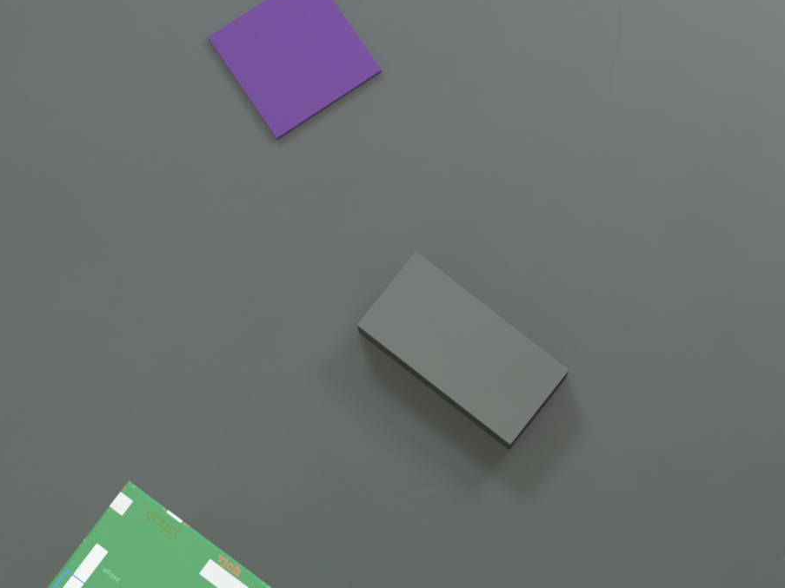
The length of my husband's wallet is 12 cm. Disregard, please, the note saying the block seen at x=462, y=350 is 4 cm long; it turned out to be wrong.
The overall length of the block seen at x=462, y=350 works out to 7 cm.
